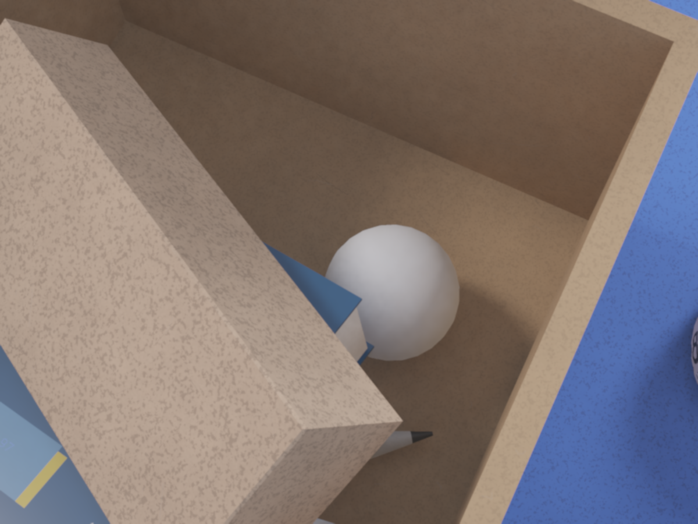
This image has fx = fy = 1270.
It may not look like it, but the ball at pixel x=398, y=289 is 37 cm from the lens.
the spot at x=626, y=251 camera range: 42 cm
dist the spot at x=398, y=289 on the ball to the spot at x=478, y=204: 7 cm
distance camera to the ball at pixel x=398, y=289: 37 cm
